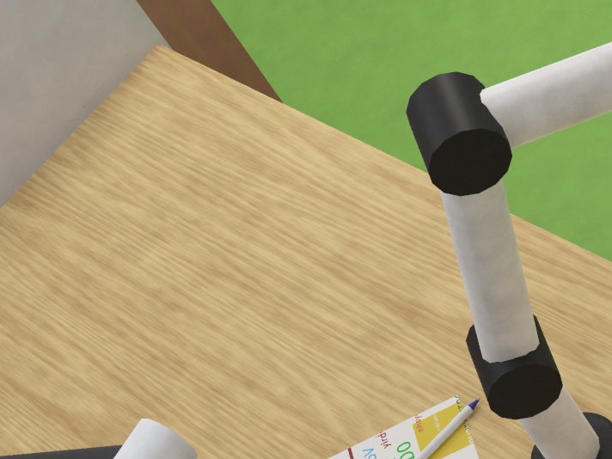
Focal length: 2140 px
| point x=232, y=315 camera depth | 2.49 m |
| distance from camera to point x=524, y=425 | 2.03 m |
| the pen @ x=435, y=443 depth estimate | 2.22 m |
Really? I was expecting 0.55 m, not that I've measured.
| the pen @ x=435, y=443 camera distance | 2.22 m |
